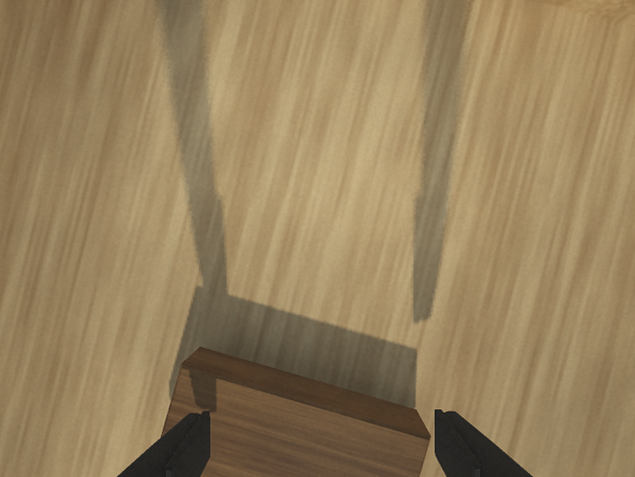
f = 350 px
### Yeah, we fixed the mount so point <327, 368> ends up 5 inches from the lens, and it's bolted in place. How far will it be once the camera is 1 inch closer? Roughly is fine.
That comes to 4 inches.

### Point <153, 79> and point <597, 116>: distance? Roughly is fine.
6 inches

